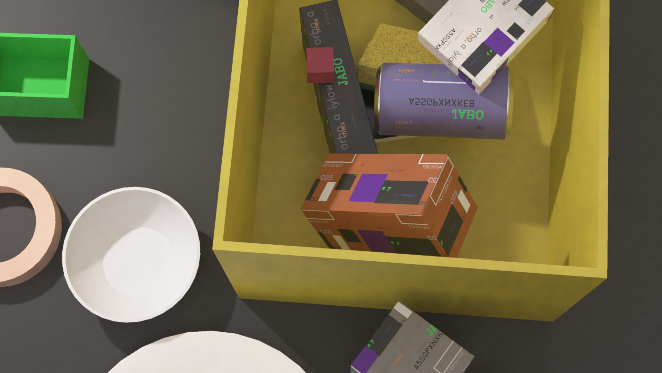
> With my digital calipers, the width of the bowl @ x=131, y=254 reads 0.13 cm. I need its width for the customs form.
Roughly 0.128 m. The 0.13 cm figure must have the wrong number or unit.
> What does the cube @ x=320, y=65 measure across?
0.024 m
